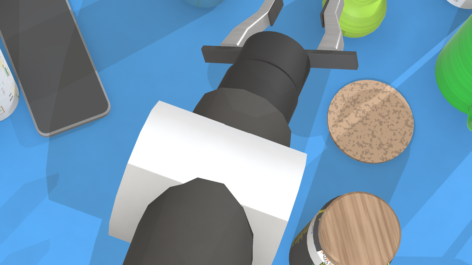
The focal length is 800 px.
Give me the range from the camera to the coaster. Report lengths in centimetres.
79.3 cm
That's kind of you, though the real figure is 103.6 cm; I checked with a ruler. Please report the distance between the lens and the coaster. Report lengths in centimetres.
103.6 cm
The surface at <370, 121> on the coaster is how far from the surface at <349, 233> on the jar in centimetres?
27.3 cm
